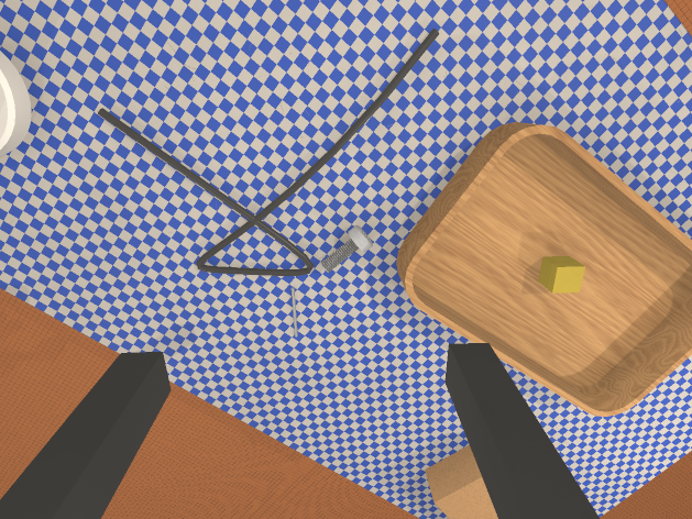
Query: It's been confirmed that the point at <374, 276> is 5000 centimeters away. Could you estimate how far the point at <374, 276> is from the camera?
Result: 5000 centimeters can't be right. It looks like about 37 centimeters.
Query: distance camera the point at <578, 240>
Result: It's roughly 36.4 centimeters from the lens.
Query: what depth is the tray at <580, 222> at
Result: About 35.8 centimeters from the camera.
